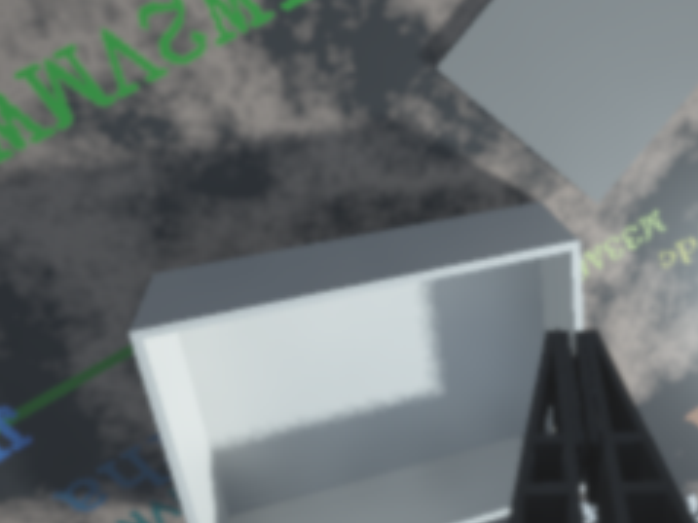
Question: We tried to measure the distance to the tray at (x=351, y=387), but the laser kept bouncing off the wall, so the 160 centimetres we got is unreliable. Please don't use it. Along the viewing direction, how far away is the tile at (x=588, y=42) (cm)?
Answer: 21.8 centimetres

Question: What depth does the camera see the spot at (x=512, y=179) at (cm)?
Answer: 24.3 centimetres

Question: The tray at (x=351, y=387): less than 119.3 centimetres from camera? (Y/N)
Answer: Y

